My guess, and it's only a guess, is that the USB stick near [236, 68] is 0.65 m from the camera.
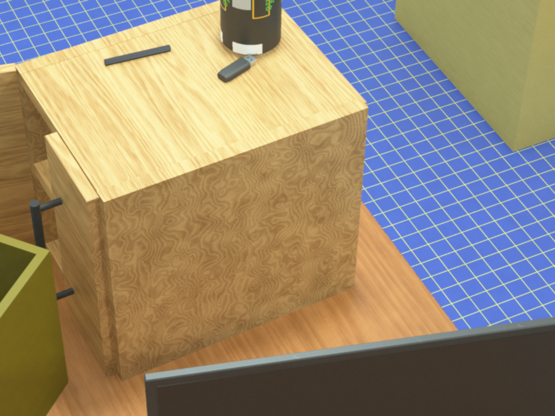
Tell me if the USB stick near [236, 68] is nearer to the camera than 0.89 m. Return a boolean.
false
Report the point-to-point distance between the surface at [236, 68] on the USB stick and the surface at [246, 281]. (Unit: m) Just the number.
0.25
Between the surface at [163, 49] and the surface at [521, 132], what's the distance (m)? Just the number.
1.71
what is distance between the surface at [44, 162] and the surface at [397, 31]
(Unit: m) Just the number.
1.97
